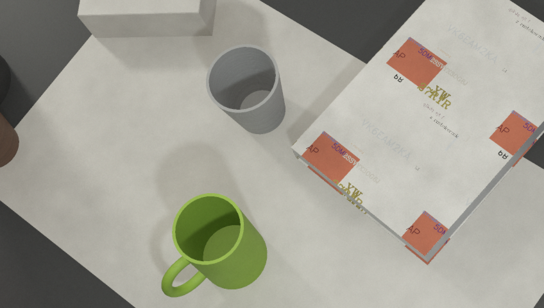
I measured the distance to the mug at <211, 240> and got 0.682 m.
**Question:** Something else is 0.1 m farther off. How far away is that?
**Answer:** Going by the figure you gave, it's 0.782 m.

